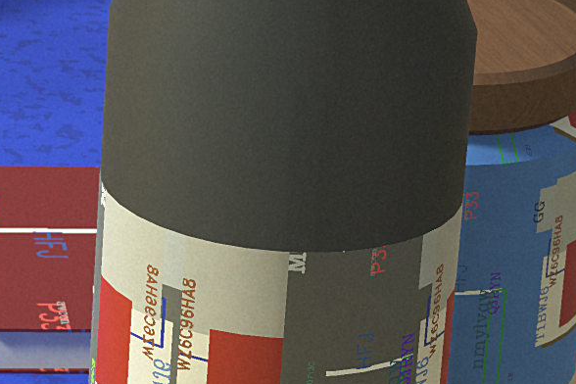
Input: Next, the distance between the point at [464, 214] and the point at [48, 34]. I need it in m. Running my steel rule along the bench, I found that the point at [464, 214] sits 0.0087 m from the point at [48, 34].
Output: About 0.453 m, going by the photo. Is 0.0087 m a typo?
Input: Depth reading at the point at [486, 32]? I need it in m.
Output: 1.001 m
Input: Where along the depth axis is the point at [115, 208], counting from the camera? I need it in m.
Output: 0.897 m
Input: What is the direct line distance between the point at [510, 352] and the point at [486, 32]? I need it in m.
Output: 0.074 m
